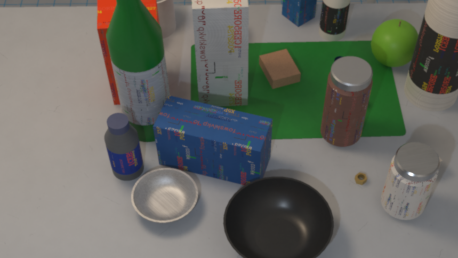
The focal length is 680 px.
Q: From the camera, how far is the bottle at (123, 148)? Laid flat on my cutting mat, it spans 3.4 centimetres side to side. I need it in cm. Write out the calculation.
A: True span ≈ 3.4 cm, as given
Endpoints: (107, 150), (139, 143)
Span in pixels = √((139 - 107)² + (150 - 143)²) = 33 px
Distance from the camera = focal length × true span / span in pixels = 680 × 3.4 / 33 = 70.1 cm
